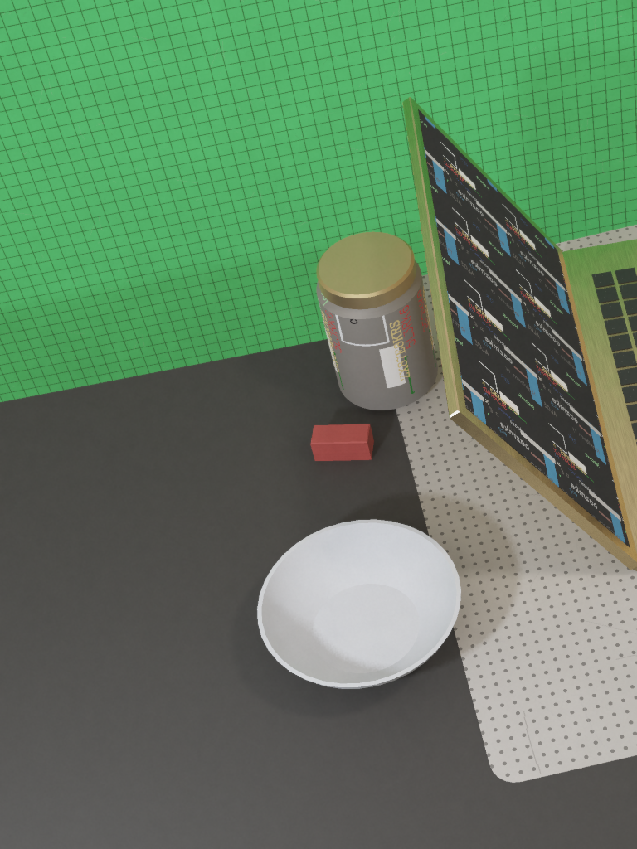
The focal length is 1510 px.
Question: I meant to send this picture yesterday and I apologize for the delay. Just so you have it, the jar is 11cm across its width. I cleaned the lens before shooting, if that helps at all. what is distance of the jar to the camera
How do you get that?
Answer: Actual size ~ 11.0 cm, as given
Endpoints: (325, 330), (427, 312)
Apparent size = sqrt((427 - 325)**2 + (330 - 312)**2) = 104 px
Depth = focal length * actual size / apparent size = 1510 * 11.0 / 104 = 159.7 cm
